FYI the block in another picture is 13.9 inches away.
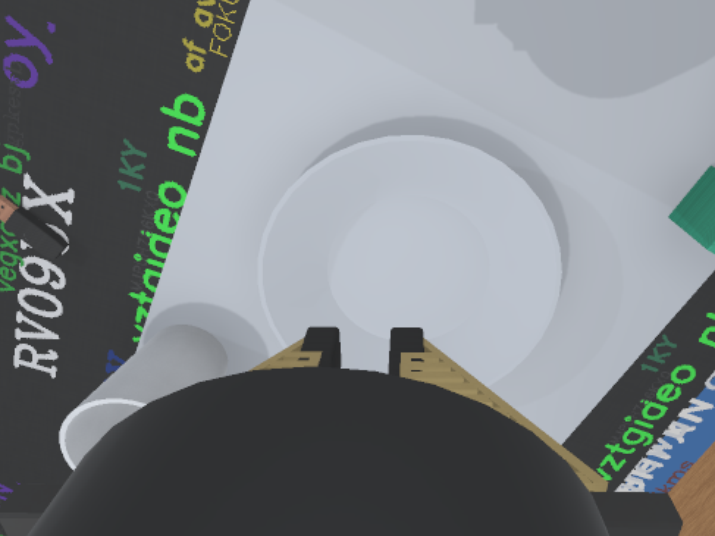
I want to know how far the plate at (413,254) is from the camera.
13.4 inches
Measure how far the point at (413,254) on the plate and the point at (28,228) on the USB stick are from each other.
9.2 inches
